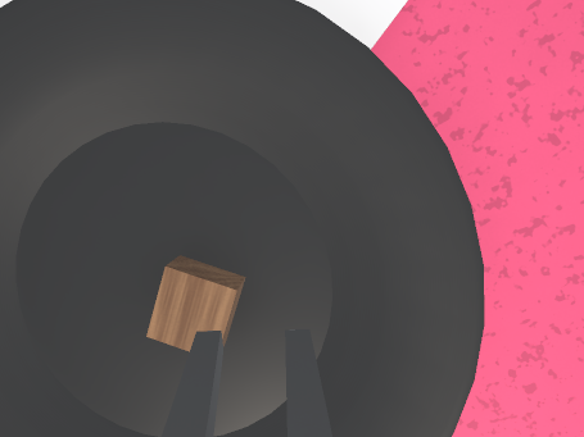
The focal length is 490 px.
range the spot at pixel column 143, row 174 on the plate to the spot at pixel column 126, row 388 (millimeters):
83
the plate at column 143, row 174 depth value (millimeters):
172
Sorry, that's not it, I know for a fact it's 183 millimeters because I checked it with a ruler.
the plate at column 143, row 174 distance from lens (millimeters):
183
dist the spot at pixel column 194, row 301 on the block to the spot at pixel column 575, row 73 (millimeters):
151
